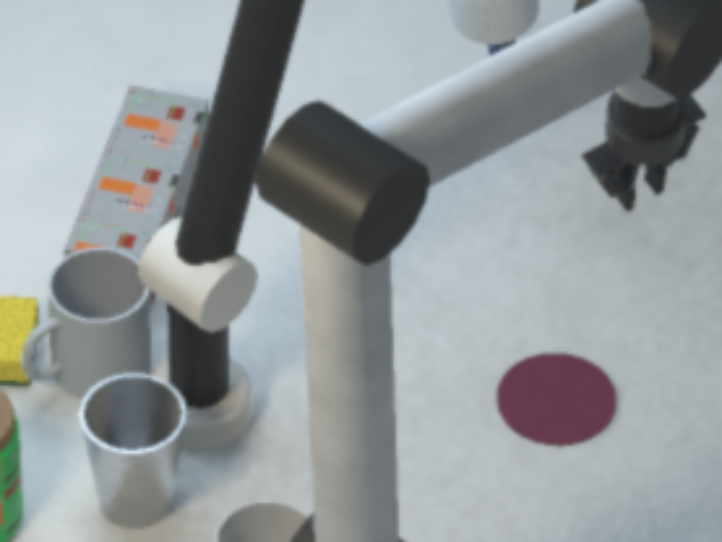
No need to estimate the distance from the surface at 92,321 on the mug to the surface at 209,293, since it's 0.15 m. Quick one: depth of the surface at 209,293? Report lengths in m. 4.24 m.
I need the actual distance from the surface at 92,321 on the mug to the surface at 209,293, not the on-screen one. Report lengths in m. 0.15 m.
